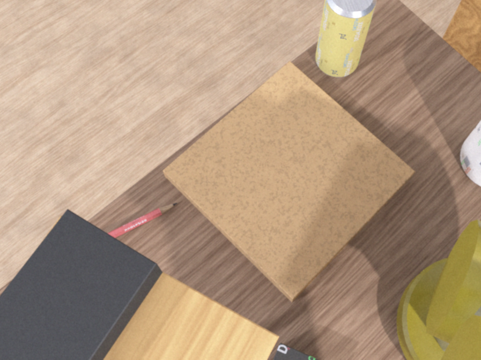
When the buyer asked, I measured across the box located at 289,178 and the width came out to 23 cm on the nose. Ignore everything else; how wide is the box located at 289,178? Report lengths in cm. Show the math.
True size = 23.0 cm (as stated)
There's nothing to calculate: the width is 23.0 cm.
